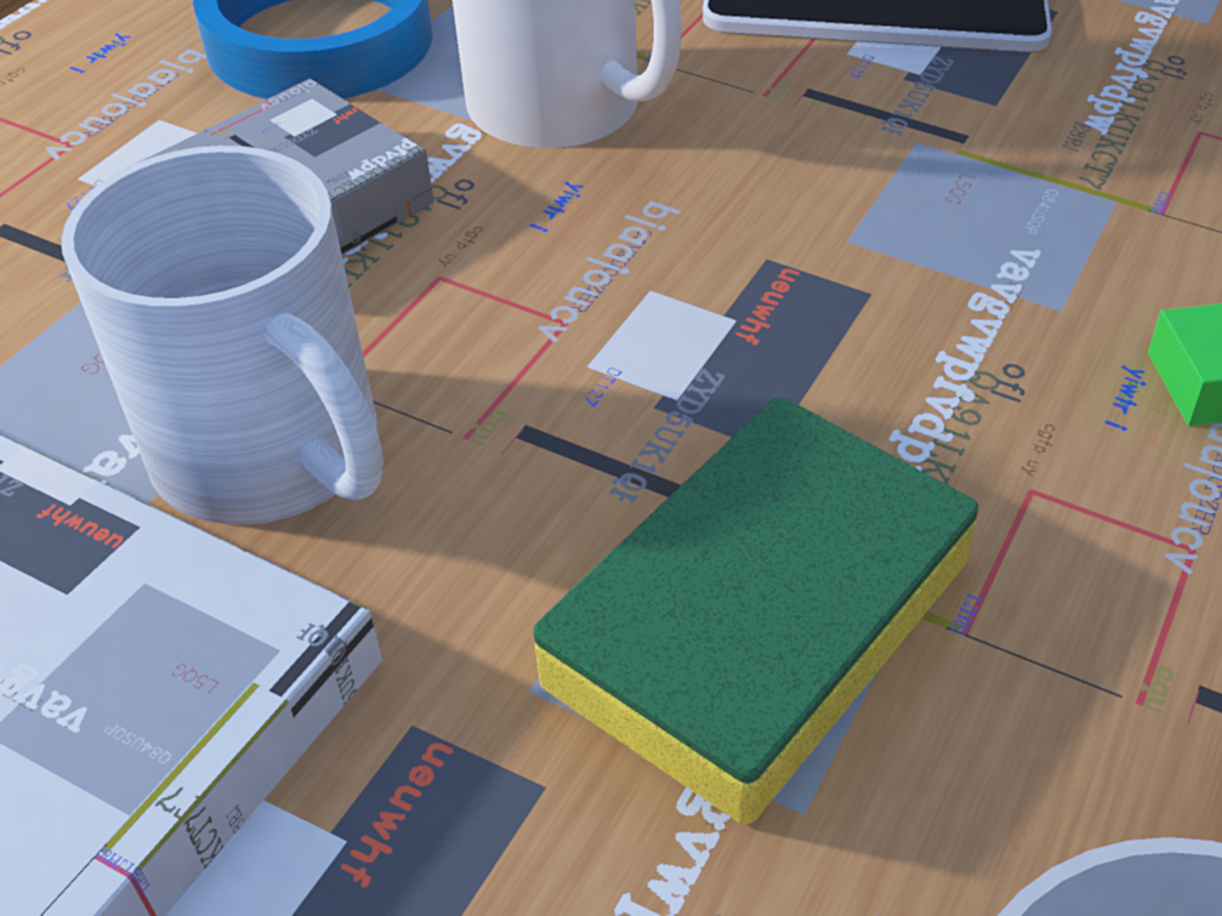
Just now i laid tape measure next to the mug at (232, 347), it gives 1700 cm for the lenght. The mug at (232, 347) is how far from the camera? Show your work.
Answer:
1700 cm can't be right, so I'll go by the picture.
Real size ≈ 11.3 cm
Edge pixels: (177, 150), (269, 521)
Size in pixels = √((269 - 177)² + (521 - 150)²) = 382 px
Focal length ≈ 1480 px
Depth = focal length × real size / size in pixels = 1480 × 11.3 / 382 = 43.8 cm
